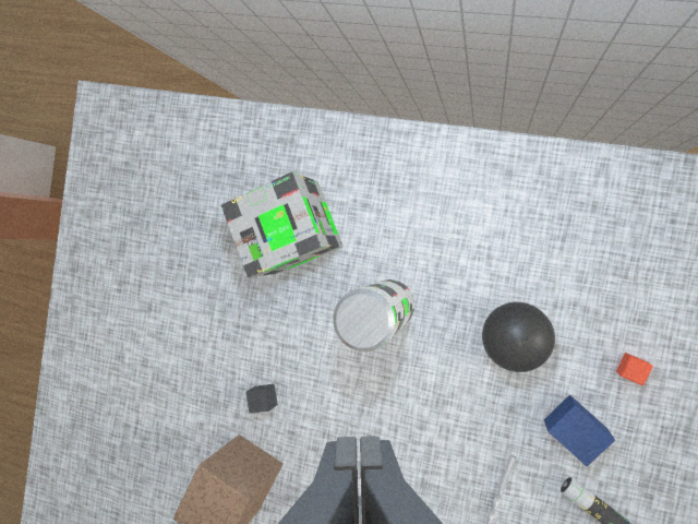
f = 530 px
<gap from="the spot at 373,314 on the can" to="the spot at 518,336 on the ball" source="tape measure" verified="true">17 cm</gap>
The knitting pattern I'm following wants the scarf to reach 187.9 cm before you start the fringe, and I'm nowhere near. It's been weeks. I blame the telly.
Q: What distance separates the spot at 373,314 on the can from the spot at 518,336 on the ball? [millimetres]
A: 170 millimetres
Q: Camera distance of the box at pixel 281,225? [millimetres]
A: about 624 millimetres
